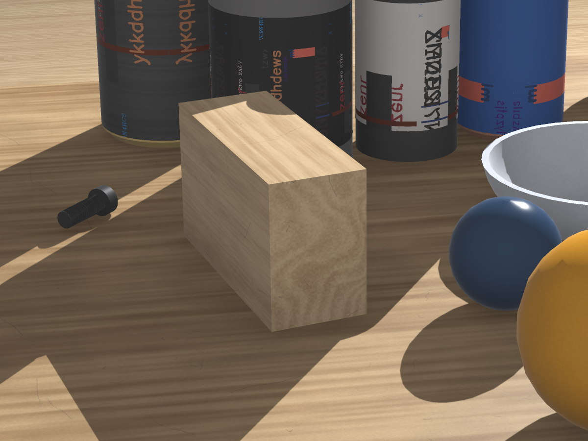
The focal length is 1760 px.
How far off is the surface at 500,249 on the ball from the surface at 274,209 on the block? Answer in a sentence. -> I'd say 0.084 m.
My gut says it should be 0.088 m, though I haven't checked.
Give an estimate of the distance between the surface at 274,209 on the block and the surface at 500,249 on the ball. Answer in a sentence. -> That's roughly 0.084 m.
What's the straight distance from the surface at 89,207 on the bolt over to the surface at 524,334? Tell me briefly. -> roughly 0.247 m
